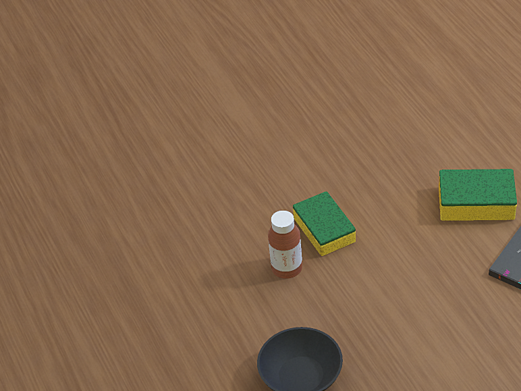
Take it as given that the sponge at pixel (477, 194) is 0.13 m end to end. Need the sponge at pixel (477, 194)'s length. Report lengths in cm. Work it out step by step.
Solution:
Actual size = 13.0 cm (your figure)
So the length is 13.0 cm.
